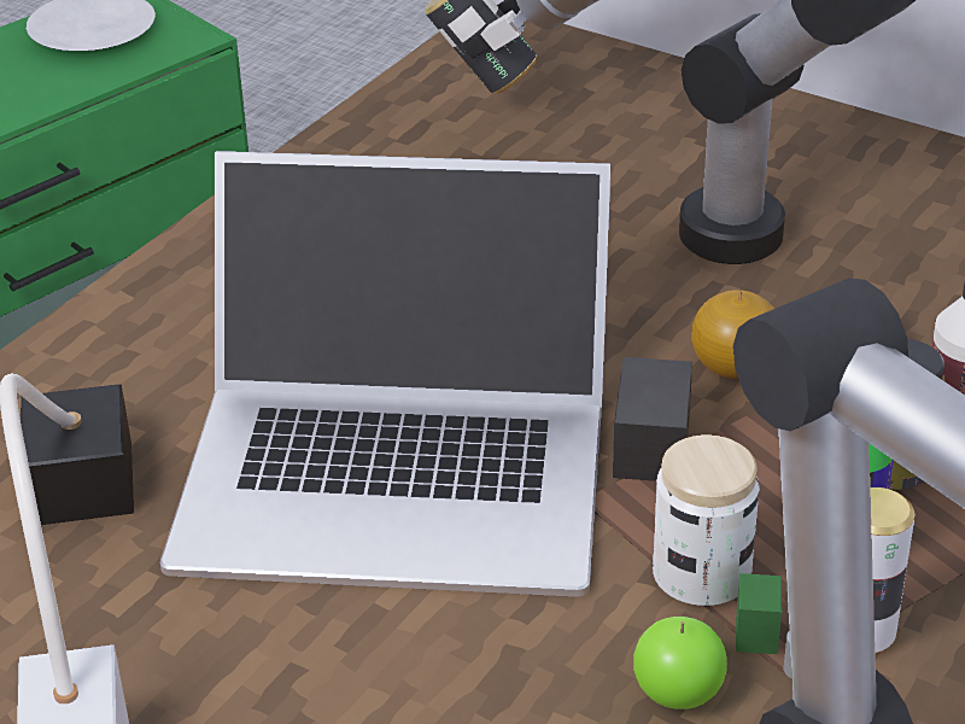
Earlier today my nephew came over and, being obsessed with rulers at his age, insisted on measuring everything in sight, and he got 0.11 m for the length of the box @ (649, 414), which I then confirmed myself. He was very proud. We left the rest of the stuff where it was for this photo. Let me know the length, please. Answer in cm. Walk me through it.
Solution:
Real size ≈ 11.0 cm (as stated)
No estimate is needed, so the answer is 11.0 cm.
